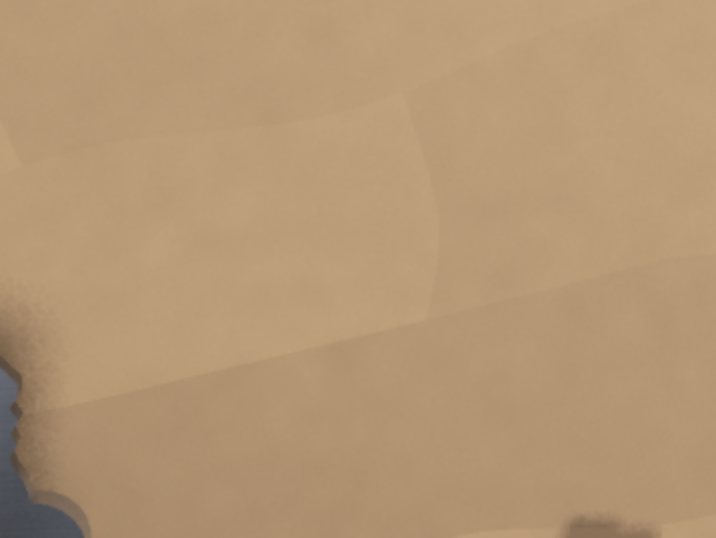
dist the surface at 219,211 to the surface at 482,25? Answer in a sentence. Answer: A straight line from the surface at 219,211 to the surface at 482,25 would be 0.038 metres long.
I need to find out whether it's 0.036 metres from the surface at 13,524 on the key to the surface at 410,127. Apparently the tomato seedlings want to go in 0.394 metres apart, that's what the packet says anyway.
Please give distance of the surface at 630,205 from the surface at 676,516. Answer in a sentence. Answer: A string stretched from the surface at 630,205 to the surface at 676,516 would measure 0.044 metres.
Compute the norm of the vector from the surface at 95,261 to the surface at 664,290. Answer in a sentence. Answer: Measured point to point, the surface at 95,261 and the surface at 664,290 are 0.071 metres apart.
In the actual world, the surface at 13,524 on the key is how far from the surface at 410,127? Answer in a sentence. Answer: Taking depth into account, the surface at 13,524 on the key and the surface at 410,127 are 0.072 metres apart.
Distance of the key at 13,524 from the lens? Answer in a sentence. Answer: The range from the camera to the key at 13,524 is 0.147 metres.
